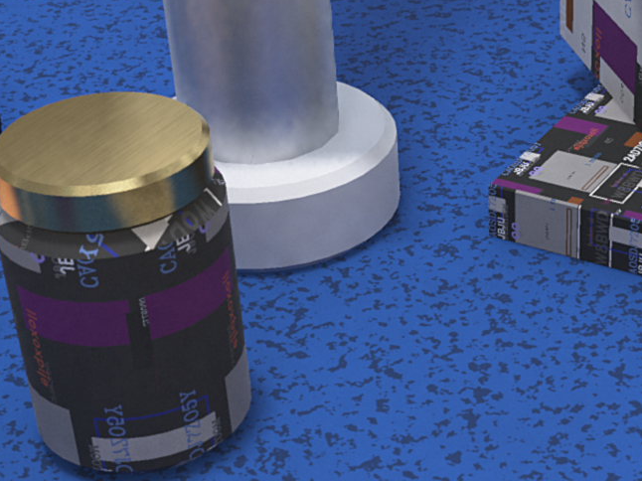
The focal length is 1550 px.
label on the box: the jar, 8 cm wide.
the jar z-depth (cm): 52
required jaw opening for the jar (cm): 8
